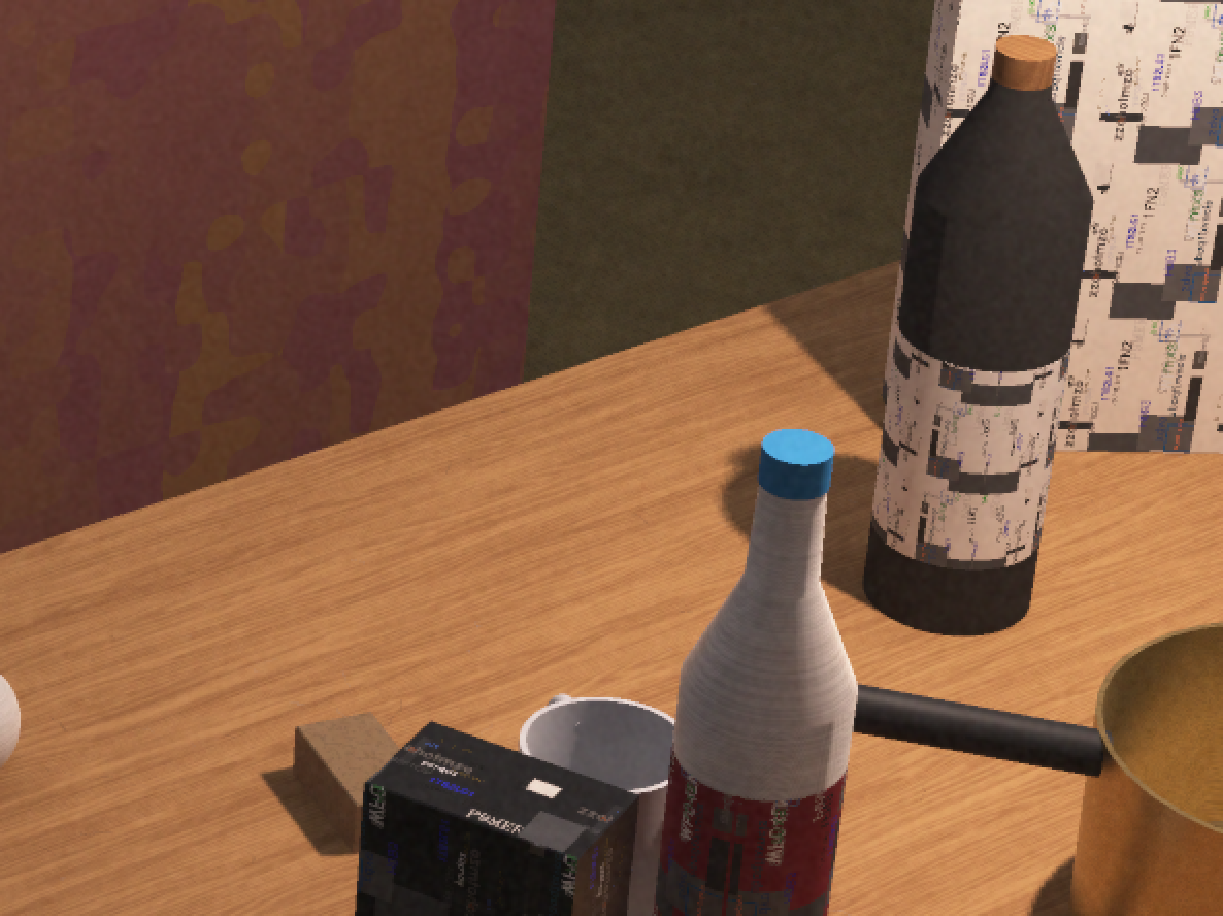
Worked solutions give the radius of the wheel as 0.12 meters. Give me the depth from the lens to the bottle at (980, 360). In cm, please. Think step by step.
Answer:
True size ≈ 31.7 cm
Opposite edges: (942, 634), (1027, 36)
Size in the image = √((1027 − 942)² + (634 − 36)²) = 604 px
Focal length ≈ 4530 px
Depth = focal length × true size ÷ size in the image = 4530 × 31.7 ÷ 604 = 237.8 cm
